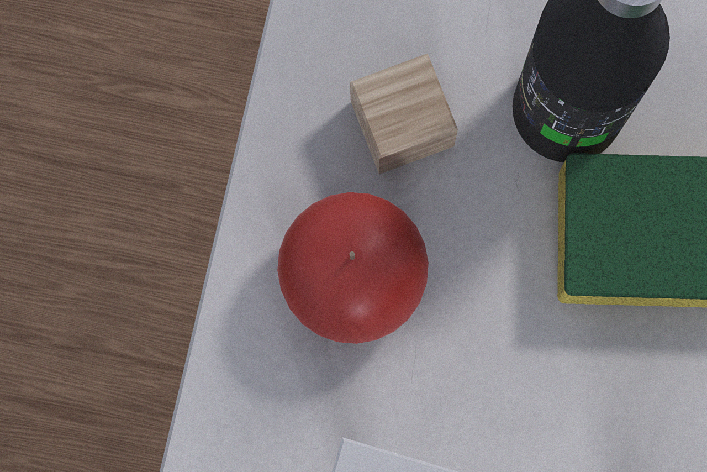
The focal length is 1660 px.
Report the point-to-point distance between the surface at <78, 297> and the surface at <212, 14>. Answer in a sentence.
I get 34.4 centimeters.

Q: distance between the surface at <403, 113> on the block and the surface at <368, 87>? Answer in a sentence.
They're about 2.2 centimeters apart.

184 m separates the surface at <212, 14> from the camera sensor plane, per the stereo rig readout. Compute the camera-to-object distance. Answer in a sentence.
That 184 m doesn't fit this picture. I'd estimate 184 centimeters.

